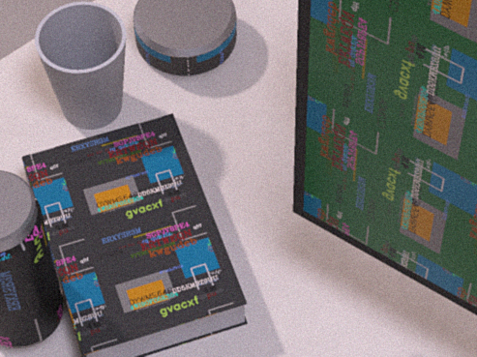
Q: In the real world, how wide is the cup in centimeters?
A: 6.2 centimeters
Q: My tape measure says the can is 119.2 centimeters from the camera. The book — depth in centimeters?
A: 107.9 centimeters
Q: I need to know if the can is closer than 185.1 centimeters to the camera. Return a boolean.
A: true
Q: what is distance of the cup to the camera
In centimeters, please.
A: 117.1 centimeters
